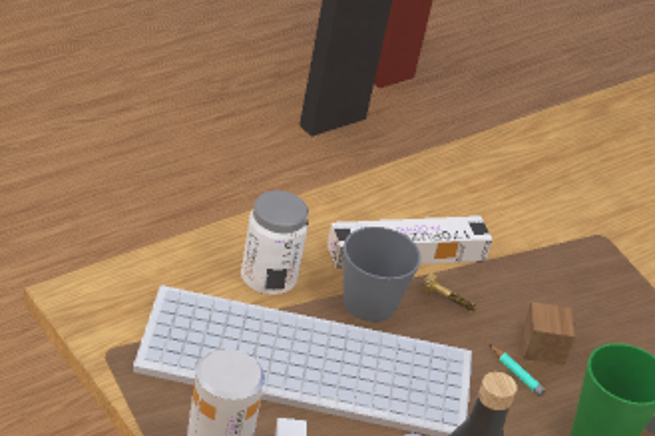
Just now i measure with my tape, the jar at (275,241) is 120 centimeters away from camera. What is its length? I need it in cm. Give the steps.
Distance ≈ 120.0 cm, as given
Edge pixels: (266, 293), (283, 191)
Span in pixels = sqrt((283 - 266)^2 + (293 - 191)^2) = 103 px
Focal length ≈ 1390 px
Real span = distance * span in pixels / focal length = 120.0 * 103 / 1390 = 8.9 cm
